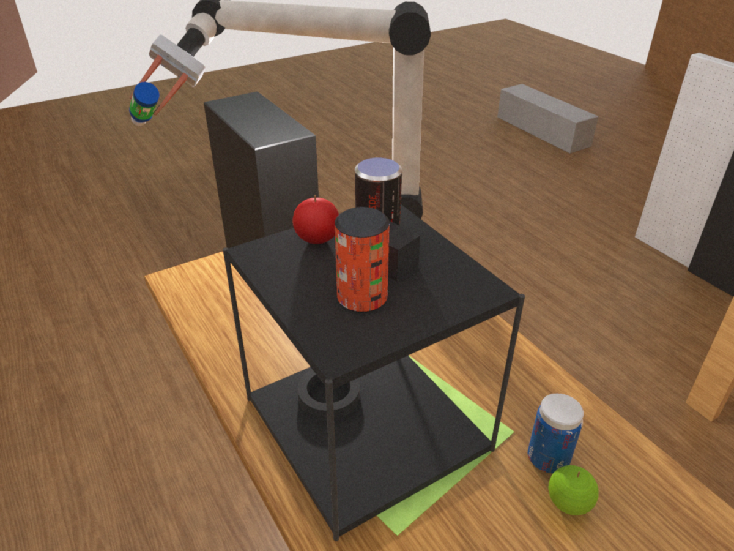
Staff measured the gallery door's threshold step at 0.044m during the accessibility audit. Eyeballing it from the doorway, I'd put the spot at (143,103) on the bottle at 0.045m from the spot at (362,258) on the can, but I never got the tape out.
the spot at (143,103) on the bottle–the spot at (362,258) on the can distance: 0.699m
